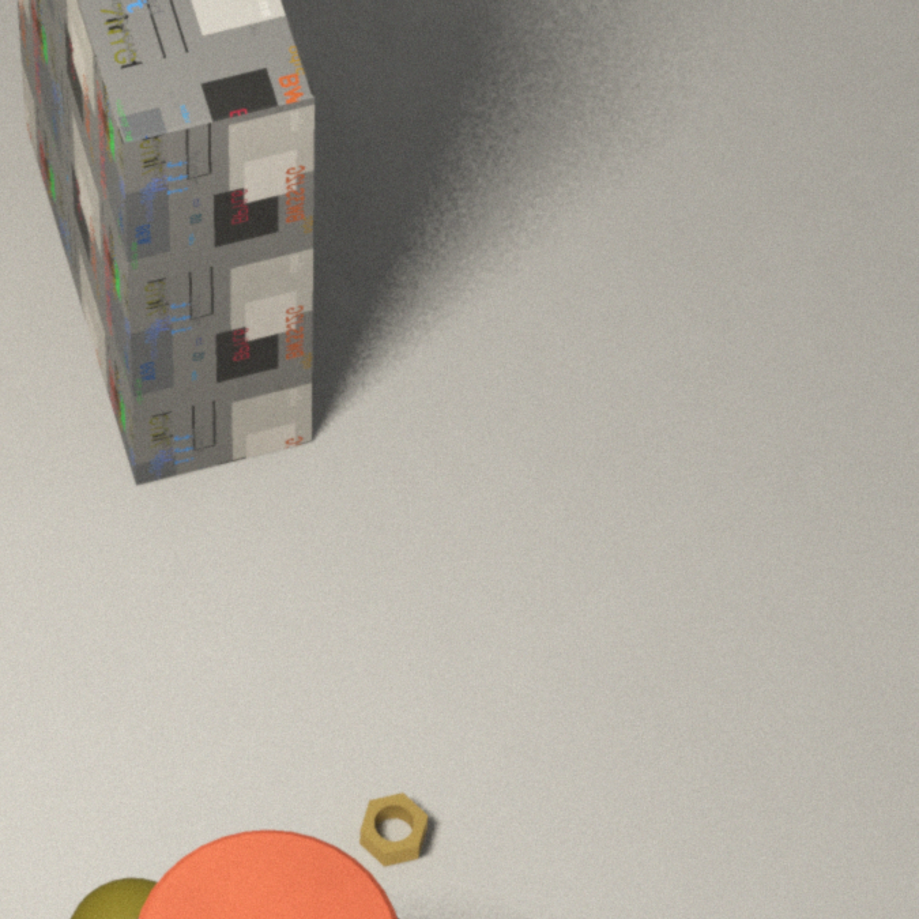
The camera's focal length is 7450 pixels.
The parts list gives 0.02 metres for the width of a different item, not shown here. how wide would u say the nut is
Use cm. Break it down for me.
Depth ~ 235.1 cm
Edge pixels: (364, 820), (424, 838)
Apparent span = sqrt((424 - 364)**2 + (838 - 820)**2) = 63 px
Real span = depth * apparent span / focal length = 235.1 * 63 / 7450 = 2.0 cm
